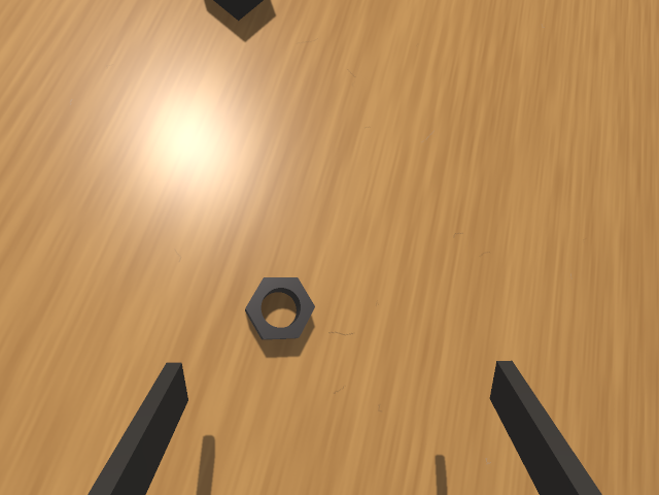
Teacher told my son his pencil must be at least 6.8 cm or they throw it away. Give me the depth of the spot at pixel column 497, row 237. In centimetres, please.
16.1

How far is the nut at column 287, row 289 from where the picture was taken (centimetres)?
12.7

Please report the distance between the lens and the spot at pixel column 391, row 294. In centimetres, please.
14.5

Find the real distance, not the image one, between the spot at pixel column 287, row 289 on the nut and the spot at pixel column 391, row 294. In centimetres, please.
4.1

